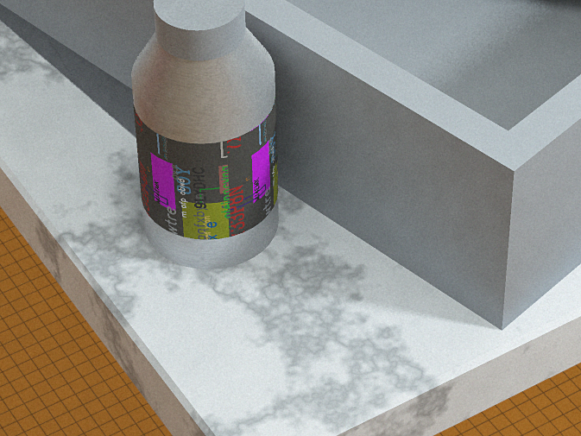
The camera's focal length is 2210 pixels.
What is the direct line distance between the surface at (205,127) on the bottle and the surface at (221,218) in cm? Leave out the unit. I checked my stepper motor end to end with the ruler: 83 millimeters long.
4.3
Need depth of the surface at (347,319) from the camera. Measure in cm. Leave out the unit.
76.2
